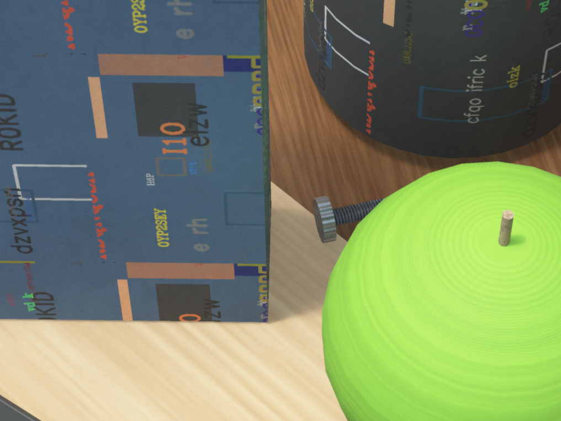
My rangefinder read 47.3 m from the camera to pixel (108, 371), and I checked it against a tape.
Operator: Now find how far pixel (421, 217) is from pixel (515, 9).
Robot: Just about 7 cm.
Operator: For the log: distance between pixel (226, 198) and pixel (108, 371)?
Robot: roughly 6.4 cm
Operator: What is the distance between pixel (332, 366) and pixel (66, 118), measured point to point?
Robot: Close to 8.1 cm.
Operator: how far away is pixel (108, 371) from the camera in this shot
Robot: I think there's been a mix-up: it looks like 47.3 cm, not 47.3 m.
